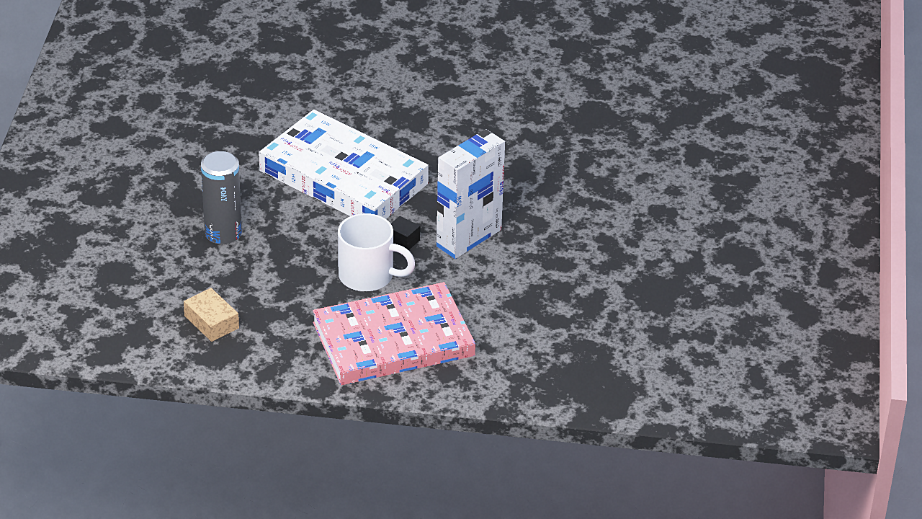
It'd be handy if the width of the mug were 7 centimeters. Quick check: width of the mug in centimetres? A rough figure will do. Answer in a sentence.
The span of the mug from edge to edge is 10 centimeters.
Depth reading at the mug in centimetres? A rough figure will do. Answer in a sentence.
The depth of the mug is 360 centimeters.
